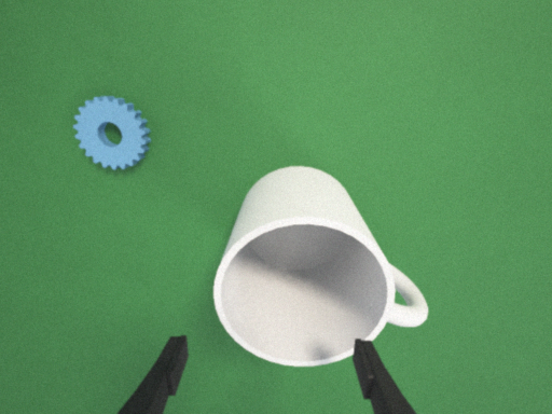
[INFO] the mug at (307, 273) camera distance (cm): 21
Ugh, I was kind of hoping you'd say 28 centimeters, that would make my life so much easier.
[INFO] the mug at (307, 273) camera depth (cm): 21
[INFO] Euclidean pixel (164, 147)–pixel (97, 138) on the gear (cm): 4
